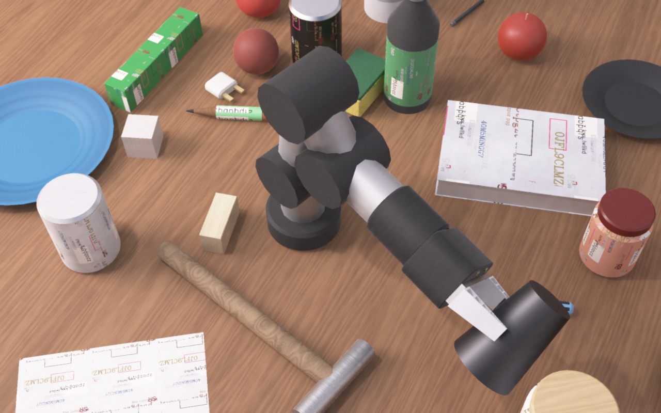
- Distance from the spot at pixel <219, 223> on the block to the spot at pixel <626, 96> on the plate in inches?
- 23.9 in
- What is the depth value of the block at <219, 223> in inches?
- 40.1 in
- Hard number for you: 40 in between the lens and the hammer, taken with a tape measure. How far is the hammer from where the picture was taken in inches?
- 40 in
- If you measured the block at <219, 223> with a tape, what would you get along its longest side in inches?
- 3.2 in
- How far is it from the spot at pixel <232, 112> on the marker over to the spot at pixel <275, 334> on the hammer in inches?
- 15.4 in
